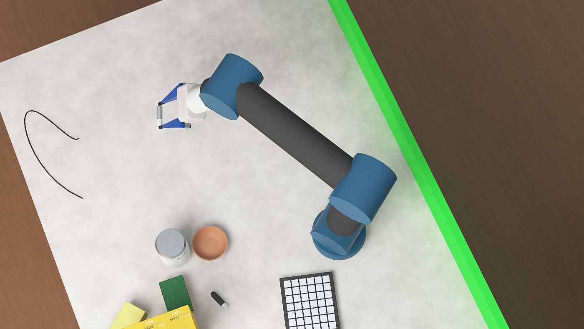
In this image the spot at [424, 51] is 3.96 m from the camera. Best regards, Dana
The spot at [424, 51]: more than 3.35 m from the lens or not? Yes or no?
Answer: Yes
